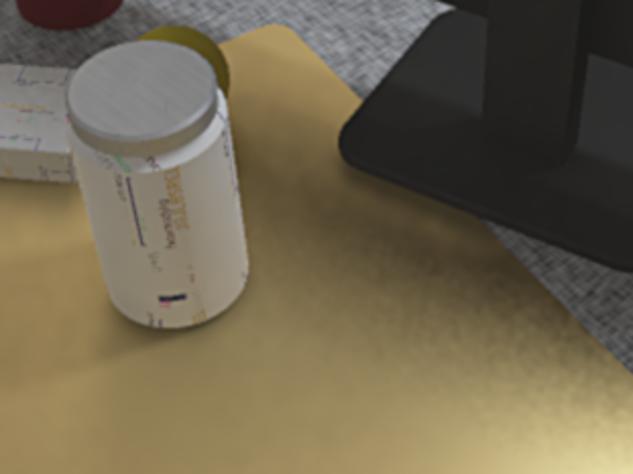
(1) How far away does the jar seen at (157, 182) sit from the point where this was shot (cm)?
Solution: Approx. 64.4 cm.
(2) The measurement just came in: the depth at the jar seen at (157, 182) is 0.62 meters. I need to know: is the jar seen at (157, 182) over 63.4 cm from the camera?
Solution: No.
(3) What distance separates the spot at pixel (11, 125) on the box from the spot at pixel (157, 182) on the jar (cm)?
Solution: Approx. 19.7 cm.
